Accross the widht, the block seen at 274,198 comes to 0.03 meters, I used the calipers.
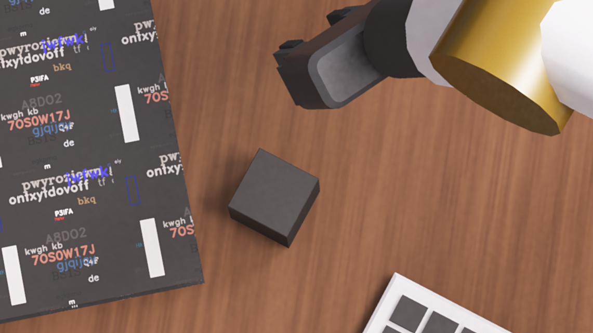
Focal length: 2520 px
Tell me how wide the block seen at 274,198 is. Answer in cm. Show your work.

Physical size = 3.0 cm (as stated)
There's nothing to calculate: the width is 3.0 cm.
